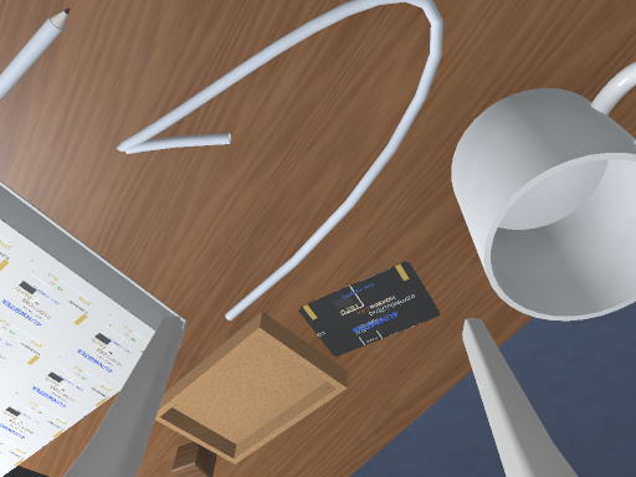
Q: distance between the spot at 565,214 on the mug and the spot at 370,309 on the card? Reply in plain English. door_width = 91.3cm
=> About 14cm, straight-line.
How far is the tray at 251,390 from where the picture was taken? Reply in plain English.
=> Depth: 42.2cm.
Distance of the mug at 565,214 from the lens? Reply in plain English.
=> Looks like 32.6cm.
